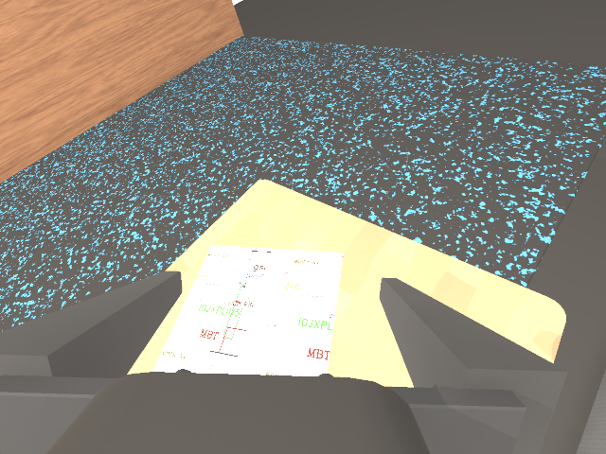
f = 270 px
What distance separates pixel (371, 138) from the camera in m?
0.5 metres
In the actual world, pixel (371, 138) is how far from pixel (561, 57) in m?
1.933 metres
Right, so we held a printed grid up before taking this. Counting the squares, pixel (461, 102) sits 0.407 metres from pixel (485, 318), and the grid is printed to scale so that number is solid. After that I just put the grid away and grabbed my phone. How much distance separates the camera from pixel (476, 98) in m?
0.498 metres
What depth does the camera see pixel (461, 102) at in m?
0.502 metres
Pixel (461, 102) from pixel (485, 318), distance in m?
0.407 metres
